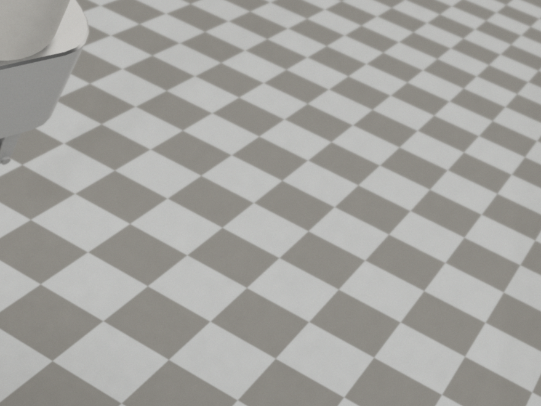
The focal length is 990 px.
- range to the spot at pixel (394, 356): 65.7cm
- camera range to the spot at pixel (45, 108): 39.6cm
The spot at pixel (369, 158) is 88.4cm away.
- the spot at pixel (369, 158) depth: 88.4cm
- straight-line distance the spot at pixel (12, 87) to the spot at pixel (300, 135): 53.5cm
